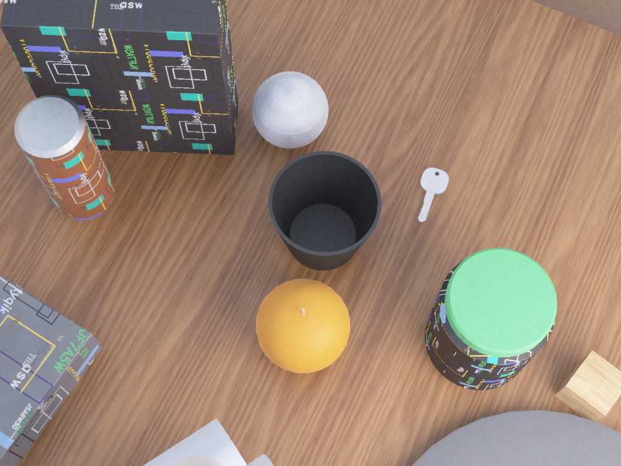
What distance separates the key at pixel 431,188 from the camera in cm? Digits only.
88
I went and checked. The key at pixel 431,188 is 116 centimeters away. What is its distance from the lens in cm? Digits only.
116
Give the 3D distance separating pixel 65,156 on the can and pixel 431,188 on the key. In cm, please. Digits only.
42
